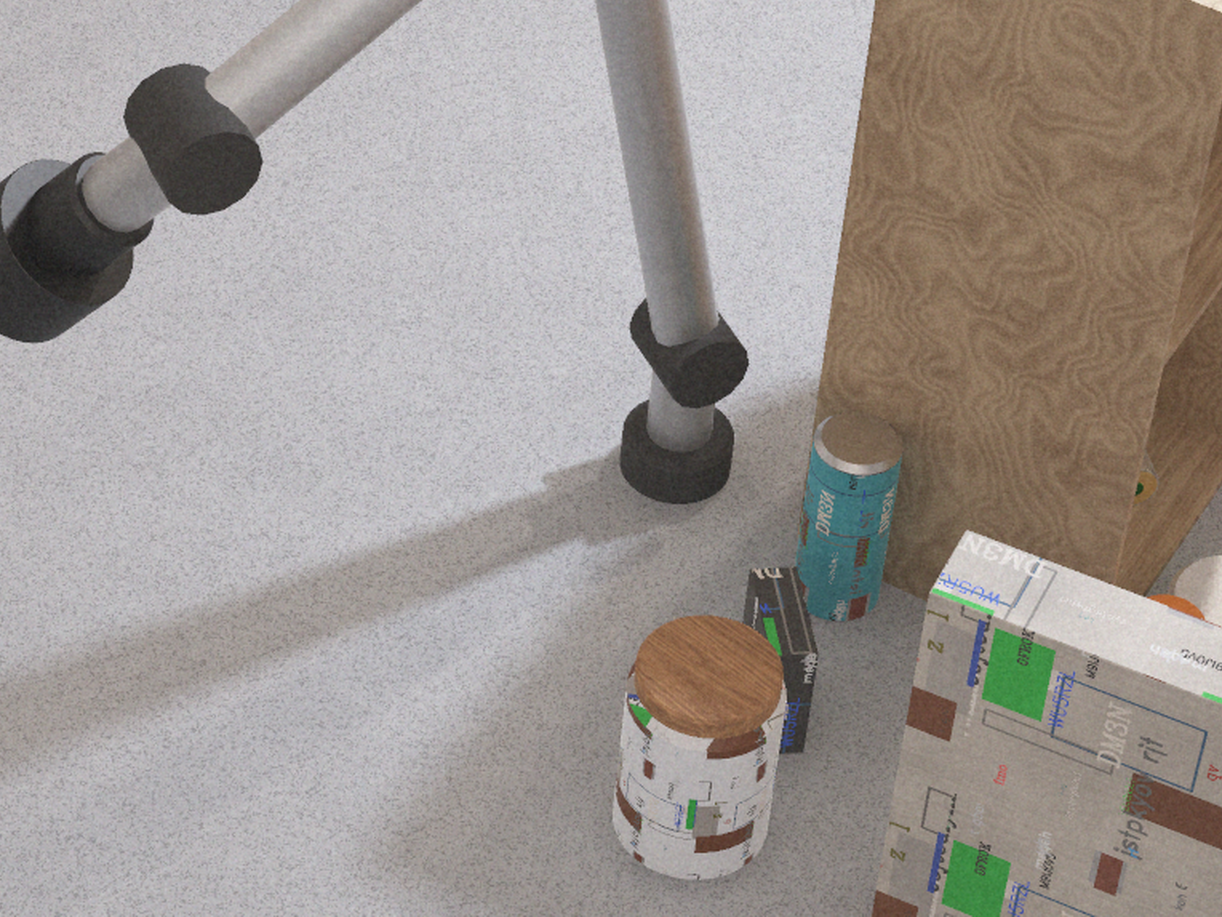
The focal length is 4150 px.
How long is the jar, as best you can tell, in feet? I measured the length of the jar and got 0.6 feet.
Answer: 0.6 feet
